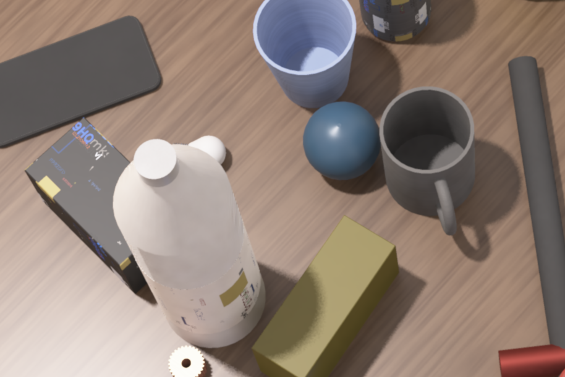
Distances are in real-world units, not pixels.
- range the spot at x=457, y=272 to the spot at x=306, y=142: 0.17 m
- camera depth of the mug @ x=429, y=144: 1.66 m
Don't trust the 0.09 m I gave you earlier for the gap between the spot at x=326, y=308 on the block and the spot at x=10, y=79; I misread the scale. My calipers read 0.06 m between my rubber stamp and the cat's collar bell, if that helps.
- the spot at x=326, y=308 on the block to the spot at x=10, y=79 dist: 0.38 m
